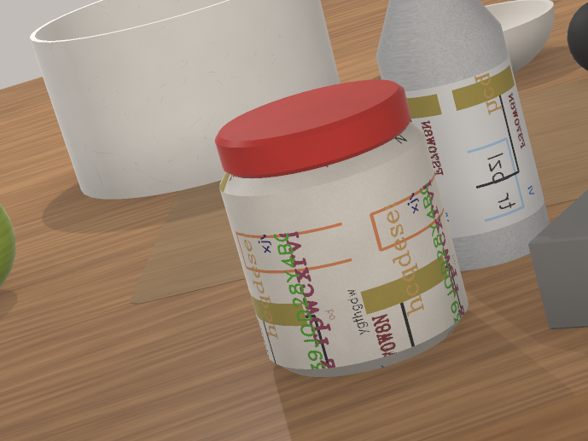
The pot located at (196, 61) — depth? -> approximately 111.3 centimetres
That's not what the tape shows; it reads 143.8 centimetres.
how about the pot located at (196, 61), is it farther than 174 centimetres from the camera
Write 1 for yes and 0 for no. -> 0
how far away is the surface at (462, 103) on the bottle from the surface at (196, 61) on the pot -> approximately 39.8 centimetres
